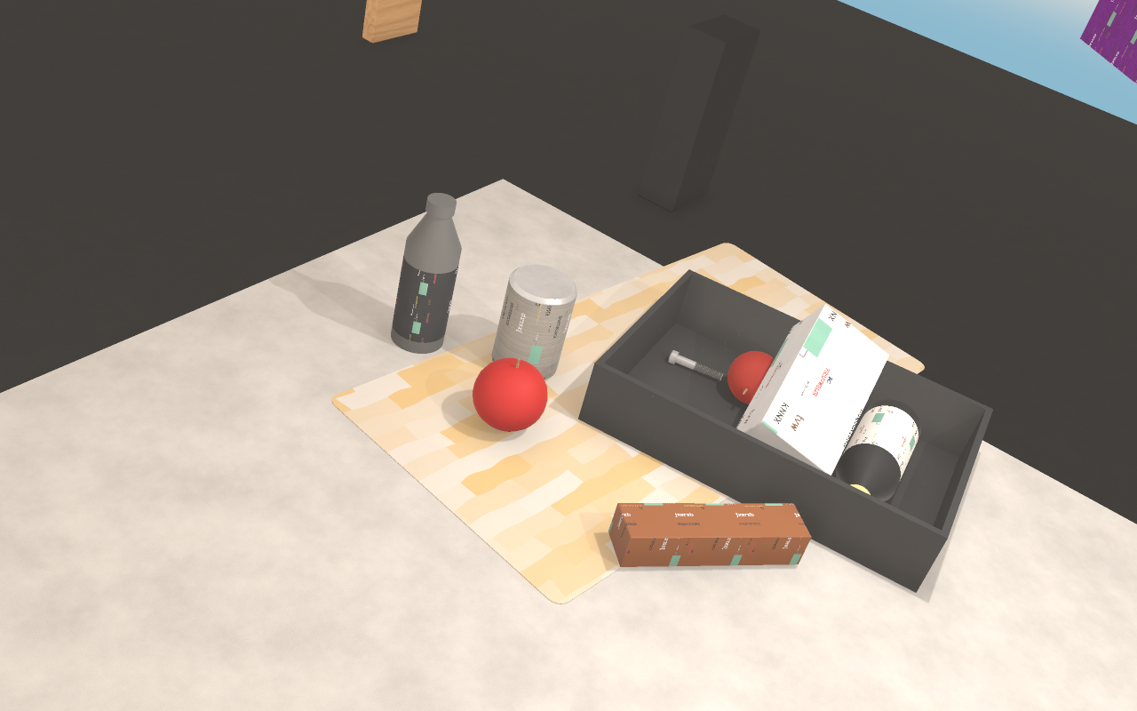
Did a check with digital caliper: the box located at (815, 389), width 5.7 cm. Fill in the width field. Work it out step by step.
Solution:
Physical span ≈ 5.7 cm (as stated)
No estimate is needed, so the answer is 5.7 cm.
